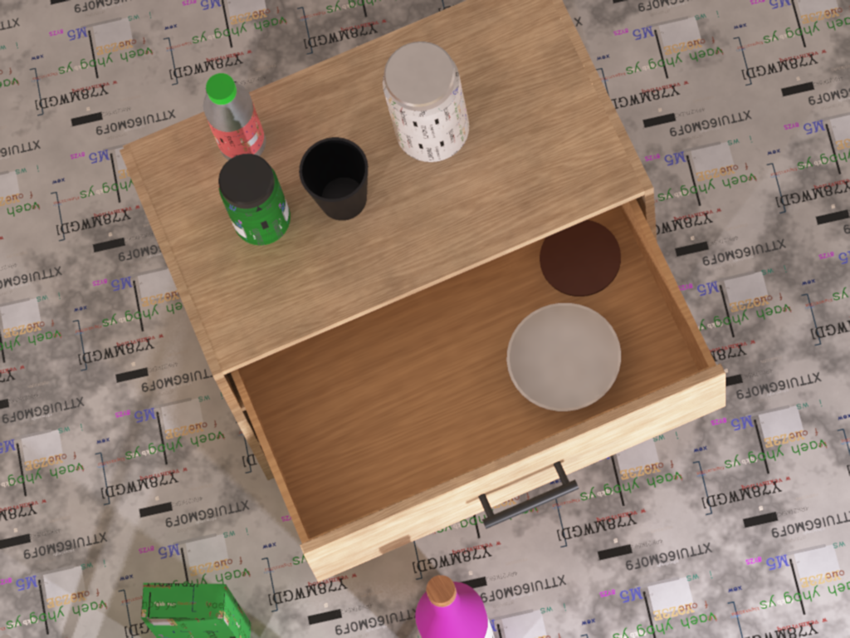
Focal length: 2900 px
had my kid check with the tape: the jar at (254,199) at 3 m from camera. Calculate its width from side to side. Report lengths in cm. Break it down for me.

Depth = 300.0 cm (given)
Edge pixels: (226, 210), (280, 188)
Apparent span = sqrt((280 - 226)^2 + (210 - 188)^2) = 58 px
Physical span = depth * apparent span / focal length = 300.0 * 58 / 2900 = 6.0 cm
